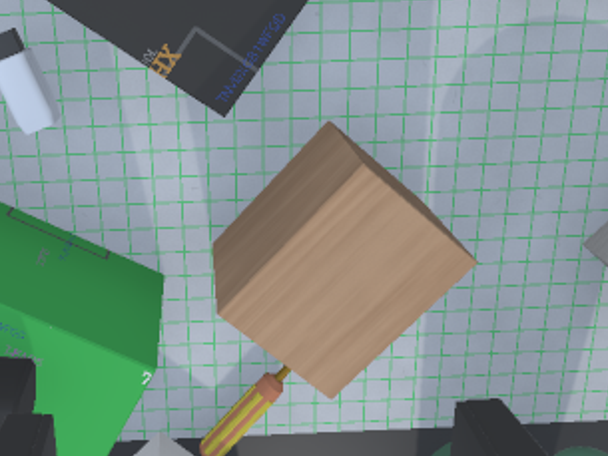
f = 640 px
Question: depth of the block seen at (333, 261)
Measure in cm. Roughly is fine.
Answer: 25

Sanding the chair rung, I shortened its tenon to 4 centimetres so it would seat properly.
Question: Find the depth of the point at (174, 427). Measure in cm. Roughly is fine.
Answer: 35

